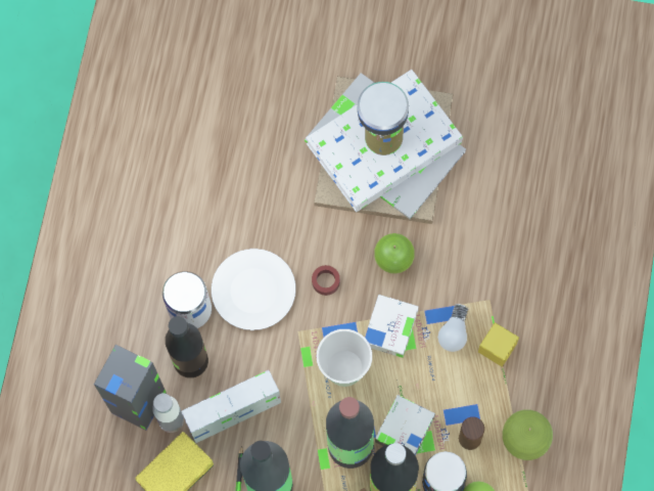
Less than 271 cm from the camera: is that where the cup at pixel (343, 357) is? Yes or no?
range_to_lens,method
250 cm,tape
Yes.

